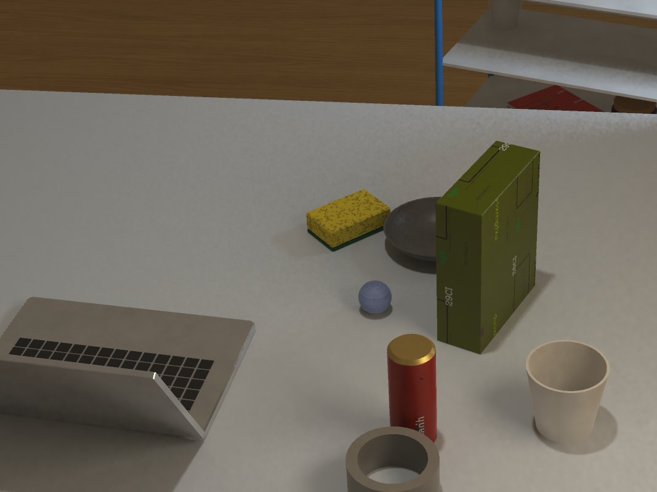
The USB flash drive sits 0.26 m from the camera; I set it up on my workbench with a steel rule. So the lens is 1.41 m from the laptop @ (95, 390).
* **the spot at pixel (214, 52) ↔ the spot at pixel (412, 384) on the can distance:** 3.01 m
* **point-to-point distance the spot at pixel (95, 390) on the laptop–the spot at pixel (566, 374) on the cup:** 0.54 m
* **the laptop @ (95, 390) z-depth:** 1.41 m
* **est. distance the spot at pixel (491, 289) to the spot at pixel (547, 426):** 0.2 m
